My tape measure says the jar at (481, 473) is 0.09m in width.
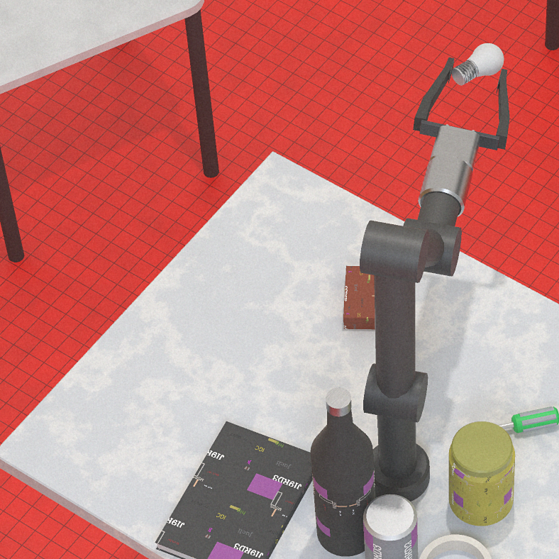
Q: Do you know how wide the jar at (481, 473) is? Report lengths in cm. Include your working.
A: Physical size ≈ 9.0 cm (your figure)
Answer: 9.0 cm
